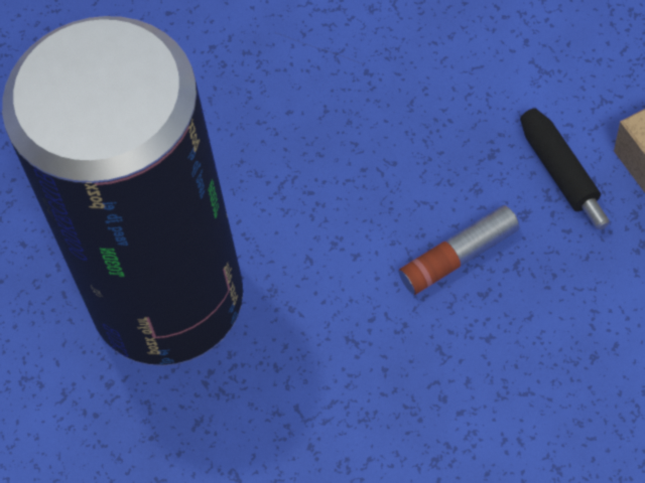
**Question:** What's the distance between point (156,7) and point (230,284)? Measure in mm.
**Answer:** 141 millimeters.

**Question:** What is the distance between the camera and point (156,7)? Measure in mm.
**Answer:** 594 millimeters.

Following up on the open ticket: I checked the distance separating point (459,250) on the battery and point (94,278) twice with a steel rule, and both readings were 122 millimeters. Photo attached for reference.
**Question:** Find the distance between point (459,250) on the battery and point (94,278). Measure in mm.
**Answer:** 122 millimeters.

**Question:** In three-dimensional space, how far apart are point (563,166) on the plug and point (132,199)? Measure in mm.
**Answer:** 169 millimeters.

